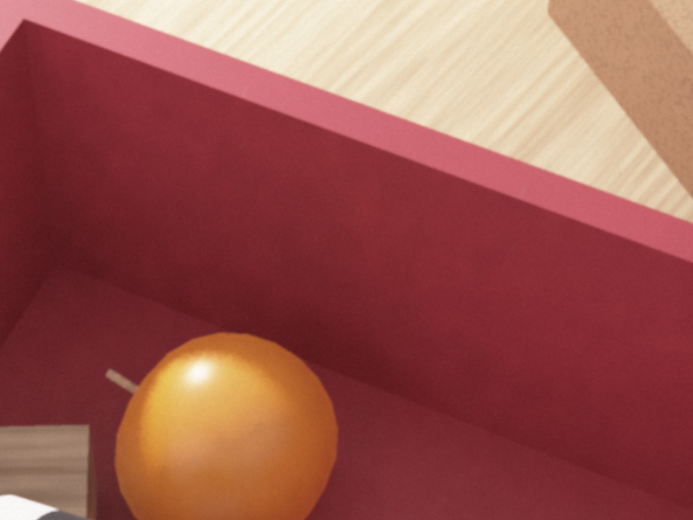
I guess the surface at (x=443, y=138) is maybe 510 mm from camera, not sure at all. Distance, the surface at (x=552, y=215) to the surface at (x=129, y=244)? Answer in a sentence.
The straight-line distance between the surface at (x=552, y=215) and the surface at (x=129, y=244) is 162 mm.
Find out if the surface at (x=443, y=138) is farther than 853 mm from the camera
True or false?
false
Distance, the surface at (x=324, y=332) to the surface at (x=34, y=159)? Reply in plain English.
Straight-line distance, the surface at (x=324, y=332) to the surface at (x=34, y=159): 103 mm.
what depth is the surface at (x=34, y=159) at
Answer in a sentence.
The z-distance from the camera to the surface at (x=34, y=159) is 769 mm.
